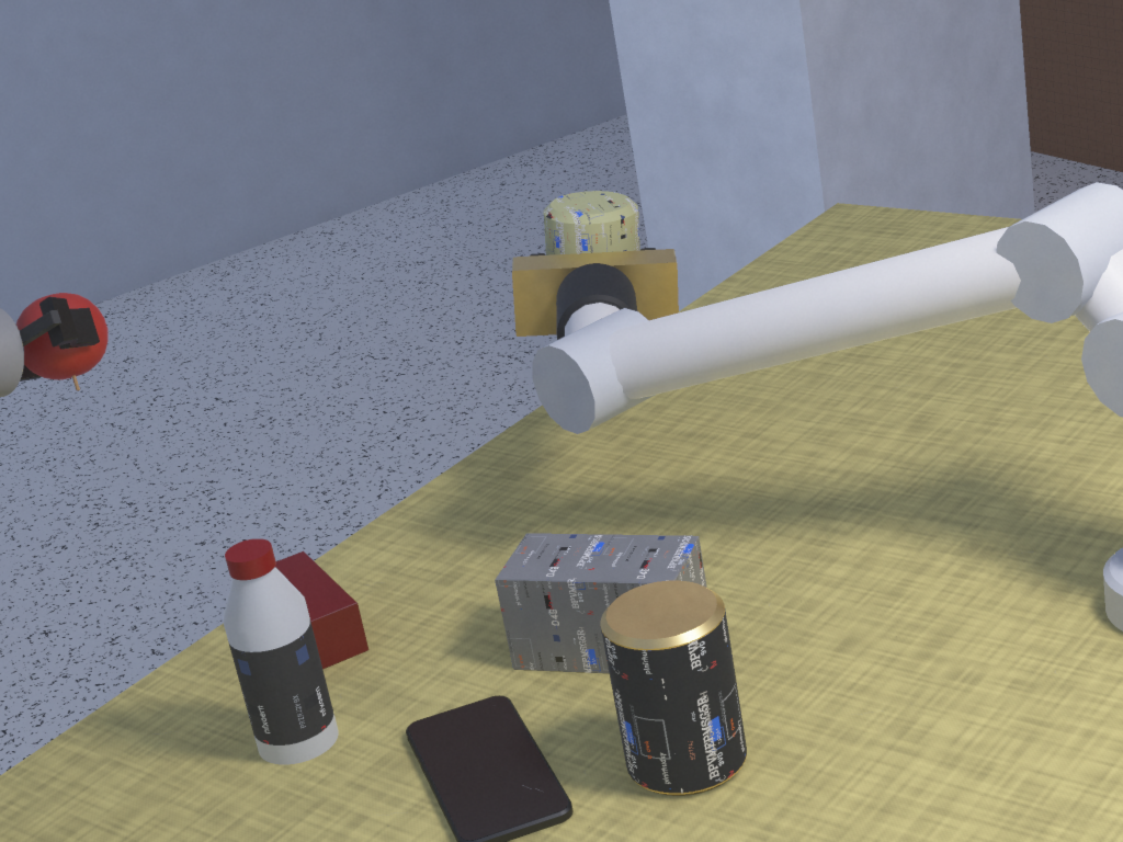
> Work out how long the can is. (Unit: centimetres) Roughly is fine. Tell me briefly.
Maybe 13 centimeters.
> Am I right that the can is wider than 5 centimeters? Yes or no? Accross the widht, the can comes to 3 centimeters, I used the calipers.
No
